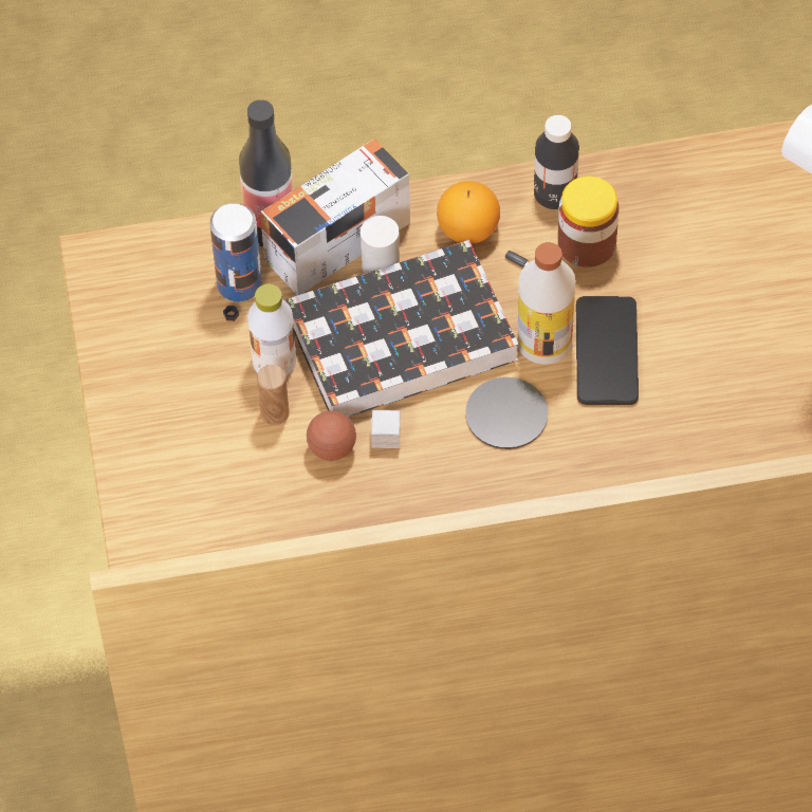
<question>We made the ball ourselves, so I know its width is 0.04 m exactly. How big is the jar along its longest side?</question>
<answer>0.08 m</answer>
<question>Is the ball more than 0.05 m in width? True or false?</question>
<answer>false</answer>
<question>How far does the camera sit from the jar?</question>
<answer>2.66 m</answer>
